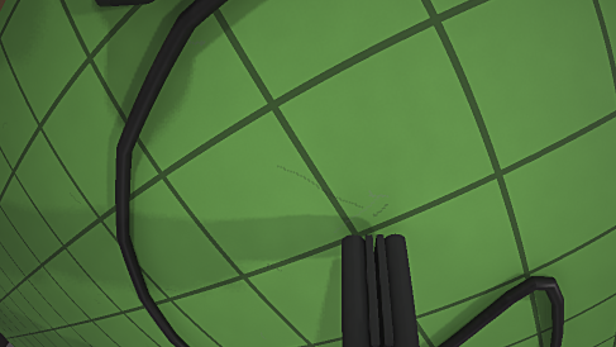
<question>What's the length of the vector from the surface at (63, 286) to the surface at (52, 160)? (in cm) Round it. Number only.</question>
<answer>10</answer>
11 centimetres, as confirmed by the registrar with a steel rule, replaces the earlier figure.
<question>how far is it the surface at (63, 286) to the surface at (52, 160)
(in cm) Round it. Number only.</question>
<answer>11</answer>
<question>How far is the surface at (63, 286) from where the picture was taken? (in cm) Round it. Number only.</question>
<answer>18</answer>
